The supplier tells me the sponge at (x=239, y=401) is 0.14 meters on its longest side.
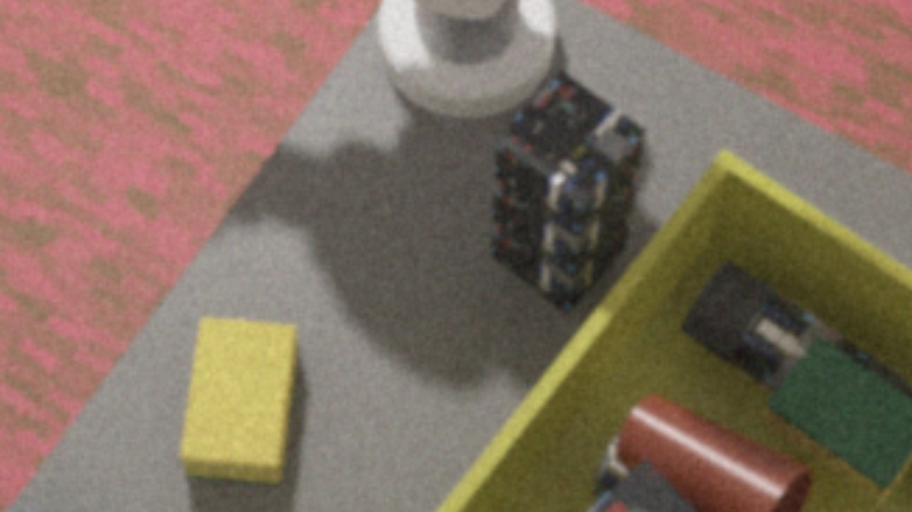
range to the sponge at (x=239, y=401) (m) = 1.97
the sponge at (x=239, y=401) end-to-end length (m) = 0.14
